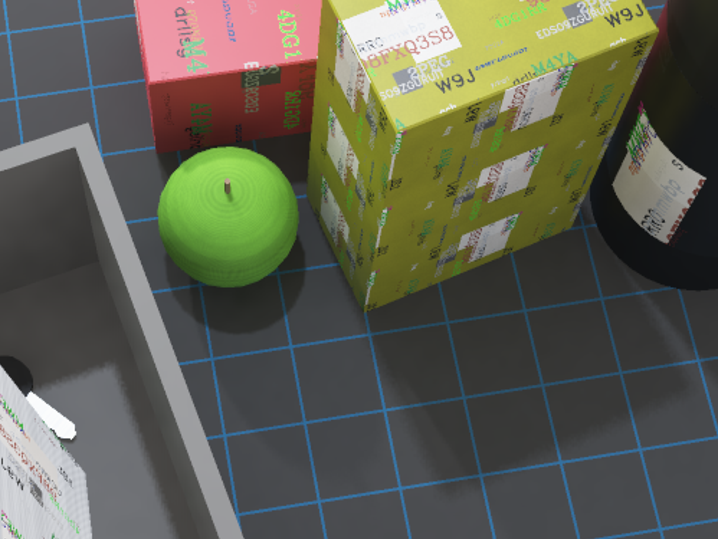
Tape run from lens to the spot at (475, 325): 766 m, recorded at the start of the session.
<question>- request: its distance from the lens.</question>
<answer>That 766 m doesn't fit this picture. I'd estimate 766 millimeters.</answer>
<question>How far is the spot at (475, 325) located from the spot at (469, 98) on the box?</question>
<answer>About 184 millimeters</answer>
